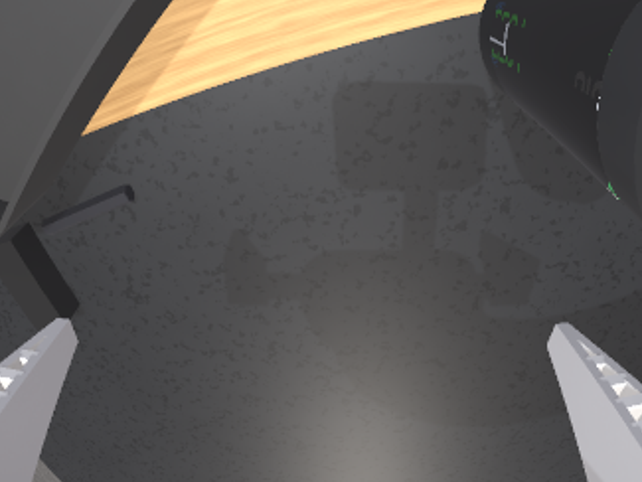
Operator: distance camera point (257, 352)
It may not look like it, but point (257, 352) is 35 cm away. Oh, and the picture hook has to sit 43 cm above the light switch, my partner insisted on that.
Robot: 35 cm
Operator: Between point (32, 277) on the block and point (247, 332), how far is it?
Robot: 16 cm
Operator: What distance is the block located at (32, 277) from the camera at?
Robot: 29.1 cm
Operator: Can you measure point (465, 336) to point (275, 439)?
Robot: 19.9 cm
